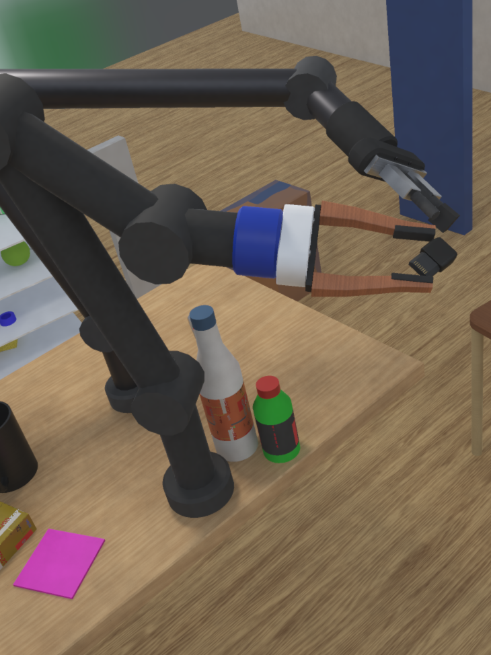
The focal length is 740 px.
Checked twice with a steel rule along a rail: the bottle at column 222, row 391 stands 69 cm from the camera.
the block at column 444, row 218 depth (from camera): 61.8 cm
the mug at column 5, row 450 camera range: 74.1 cm
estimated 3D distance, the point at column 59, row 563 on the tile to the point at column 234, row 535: 79.1 cm
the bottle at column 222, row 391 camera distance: 69 cm
